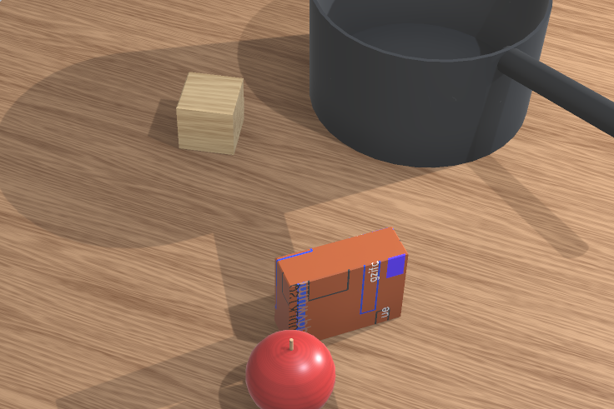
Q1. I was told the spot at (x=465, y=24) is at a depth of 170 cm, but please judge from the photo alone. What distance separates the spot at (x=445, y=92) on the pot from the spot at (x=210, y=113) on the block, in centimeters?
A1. Around 19 centimeters.

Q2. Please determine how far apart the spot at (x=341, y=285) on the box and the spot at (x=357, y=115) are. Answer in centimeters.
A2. Around 19.9 centimeters.

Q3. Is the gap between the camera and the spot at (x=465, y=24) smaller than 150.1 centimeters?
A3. Yes.

